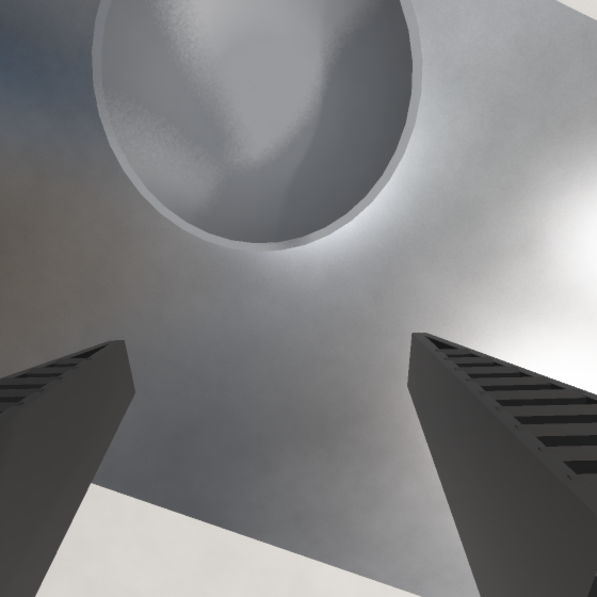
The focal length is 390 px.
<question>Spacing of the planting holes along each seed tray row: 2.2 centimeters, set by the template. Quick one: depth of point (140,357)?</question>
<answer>18.5 centimeters</answer>
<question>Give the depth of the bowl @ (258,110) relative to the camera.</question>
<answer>14.5 centimeters</answer>
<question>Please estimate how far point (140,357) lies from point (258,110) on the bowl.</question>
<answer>12.3 centimeters</answer>
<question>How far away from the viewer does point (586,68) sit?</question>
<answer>14 centimeters</answer>
